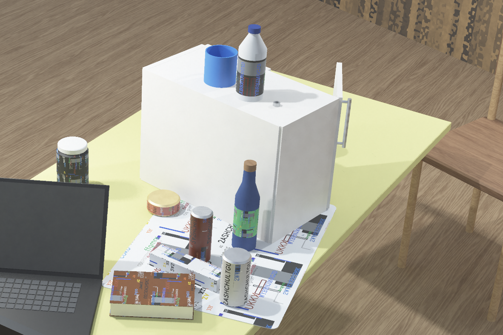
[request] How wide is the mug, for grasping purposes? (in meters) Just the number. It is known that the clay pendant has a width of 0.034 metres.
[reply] 0.08
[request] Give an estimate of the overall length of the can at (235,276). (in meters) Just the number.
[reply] 0.13
